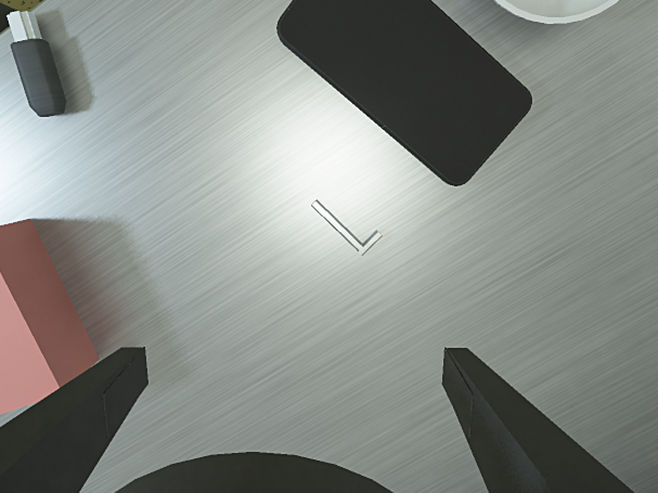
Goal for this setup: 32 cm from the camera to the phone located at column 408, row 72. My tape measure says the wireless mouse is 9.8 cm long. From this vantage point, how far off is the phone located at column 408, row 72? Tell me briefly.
Looks like 25.8 cm.
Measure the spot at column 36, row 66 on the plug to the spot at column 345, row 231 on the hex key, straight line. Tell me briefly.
approx 19.4 cm
